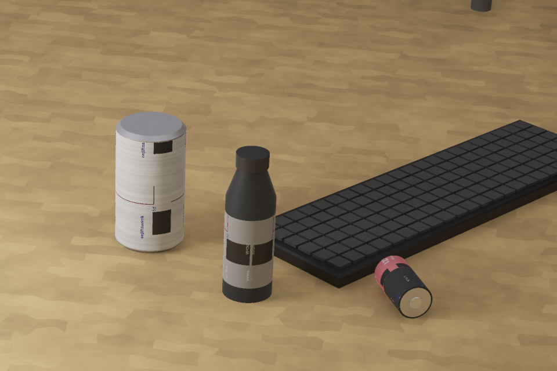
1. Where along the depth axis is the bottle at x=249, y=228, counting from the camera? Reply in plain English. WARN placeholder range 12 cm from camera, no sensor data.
Measured from the camera, the bottle at x=249, y=228 is 152 cm away.
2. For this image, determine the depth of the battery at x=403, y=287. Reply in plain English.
The distance between the lens and the battery at x=403, y=287 is 153 cm.
